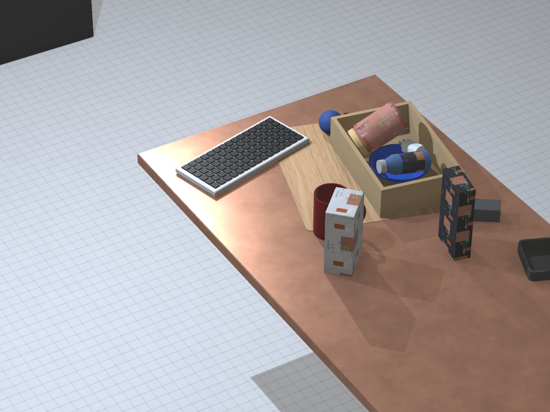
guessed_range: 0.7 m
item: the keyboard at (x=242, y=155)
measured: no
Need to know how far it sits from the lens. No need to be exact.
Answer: Approx. 4.4 m
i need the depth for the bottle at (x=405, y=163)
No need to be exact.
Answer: Approx. 4.3 m
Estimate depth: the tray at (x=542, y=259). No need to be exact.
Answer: Approx. 4.2 m
